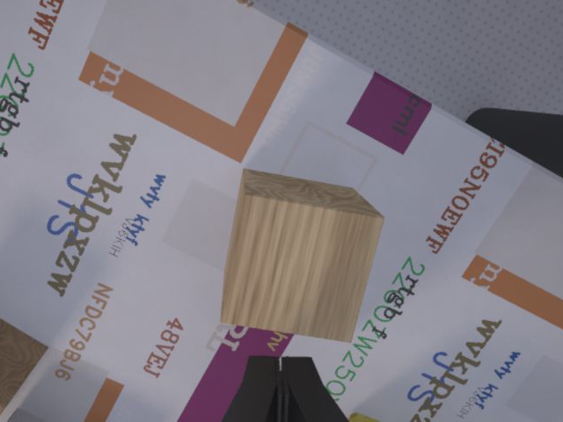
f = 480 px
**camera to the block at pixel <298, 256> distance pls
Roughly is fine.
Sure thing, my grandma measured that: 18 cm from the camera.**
18 cm

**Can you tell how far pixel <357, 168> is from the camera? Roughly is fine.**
~23 cm

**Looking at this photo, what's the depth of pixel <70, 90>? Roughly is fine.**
~21 cm

